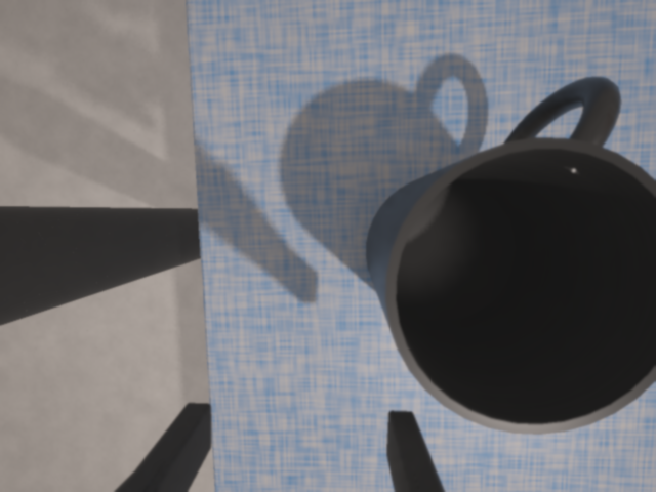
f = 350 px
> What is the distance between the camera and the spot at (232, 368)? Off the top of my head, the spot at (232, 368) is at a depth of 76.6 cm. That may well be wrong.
21.7 cm
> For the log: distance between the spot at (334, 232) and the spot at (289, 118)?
7 cm
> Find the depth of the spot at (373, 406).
21.5 cm
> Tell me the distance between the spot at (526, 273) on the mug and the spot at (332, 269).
10.3 cm
